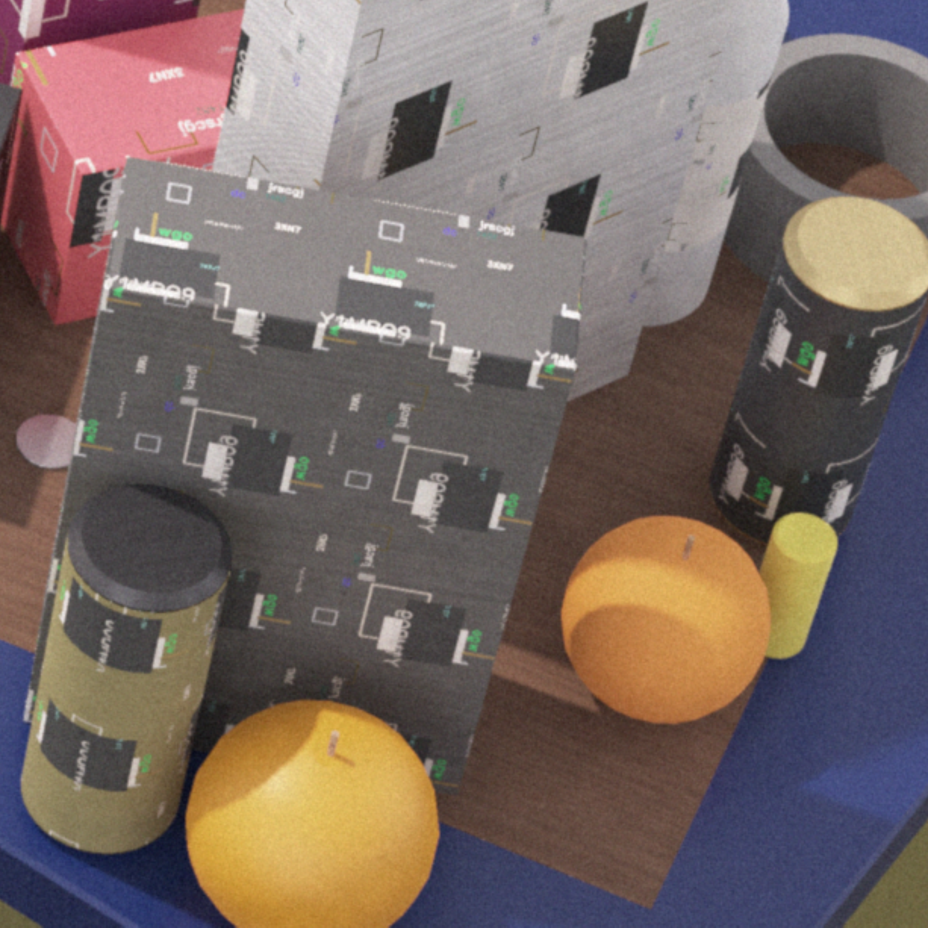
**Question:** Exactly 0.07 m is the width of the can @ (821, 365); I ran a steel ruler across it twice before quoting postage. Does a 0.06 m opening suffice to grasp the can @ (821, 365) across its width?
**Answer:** no

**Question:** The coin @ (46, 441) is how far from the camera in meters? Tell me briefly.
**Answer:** 2.7 m.

